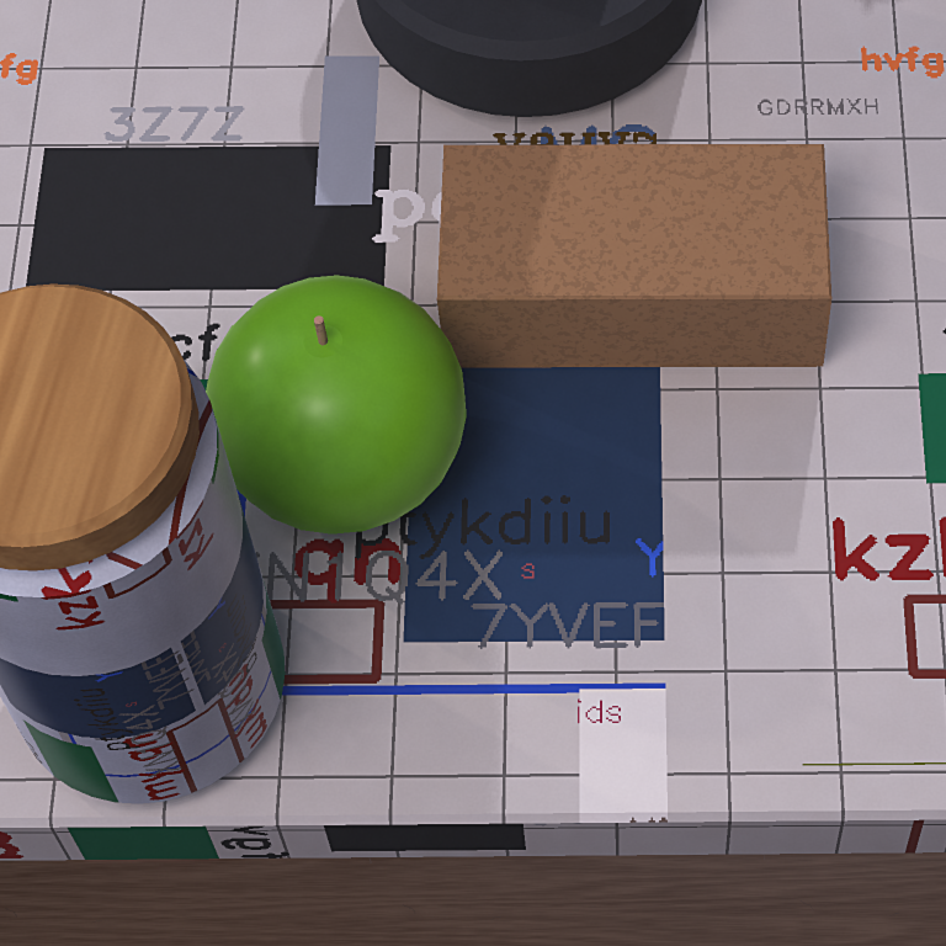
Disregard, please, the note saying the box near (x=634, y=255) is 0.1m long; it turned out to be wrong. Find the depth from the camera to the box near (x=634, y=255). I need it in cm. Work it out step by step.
Physical span ≈ 10.9 cm
Opposite edges: (439, 255), (829, 255)
Span in the image = 829 - 439 = 390 px
Focal length ≈ 2440 px
Distance from the camera = focal length × physical span / span in the image = 2440 × 10.9 / 390 = 68.2 cm
